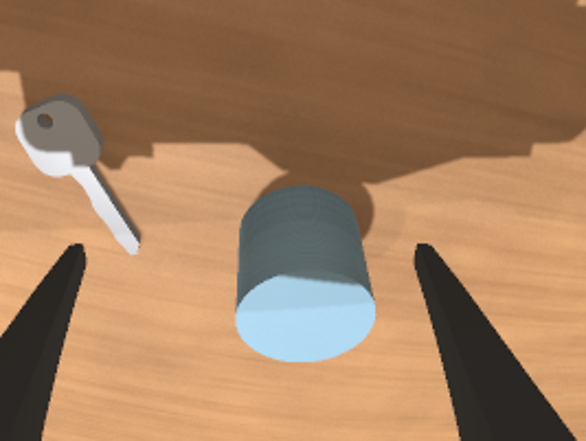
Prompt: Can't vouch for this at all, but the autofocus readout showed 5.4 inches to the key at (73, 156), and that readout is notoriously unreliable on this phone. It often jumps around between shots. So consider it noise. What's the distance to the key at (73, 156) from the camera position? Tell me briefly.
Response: It's 5.1 inches away.

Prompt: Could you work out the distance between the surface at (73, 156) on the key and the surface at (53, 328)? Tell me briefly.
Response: roughly 1.9 inches

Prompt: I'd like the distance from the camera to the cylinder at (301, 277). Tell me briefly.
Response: Maybe 4.7 inches.

